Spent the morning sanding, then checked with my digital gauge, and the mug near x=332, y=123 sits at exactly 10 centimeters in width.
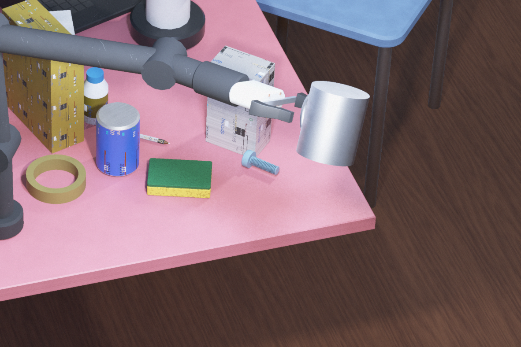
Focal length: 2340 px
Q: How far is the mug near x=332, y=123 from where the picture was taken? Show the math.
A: Physical span ≈ 10.0 cm, as given
Opposite edges: (300, 116), (361, 130)
Apparent span = √((361 − 300)² + (130 − 116)²) = 63 px
Distance from the camera = focal length × physical span / apparent span = 2340 × 10.0 / 63 = 371.4 cm
